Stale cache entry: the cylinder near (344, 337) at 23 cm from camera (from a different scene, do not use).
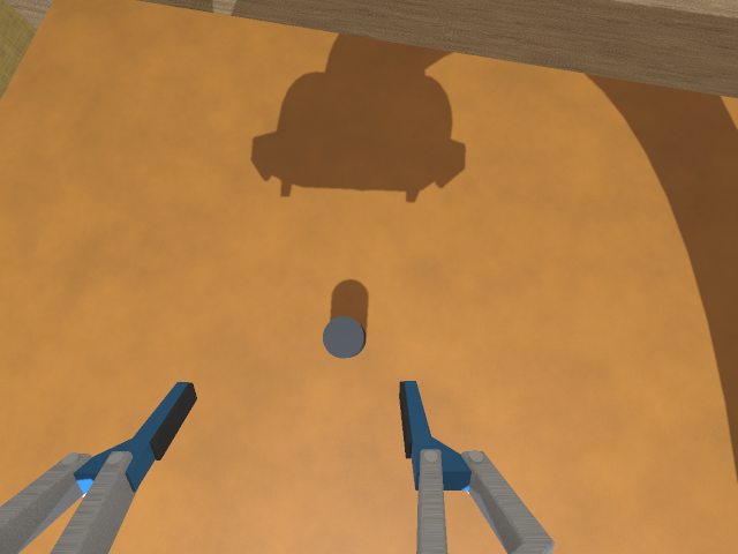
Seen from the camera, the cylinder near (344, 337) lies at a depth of 24.6 cm.
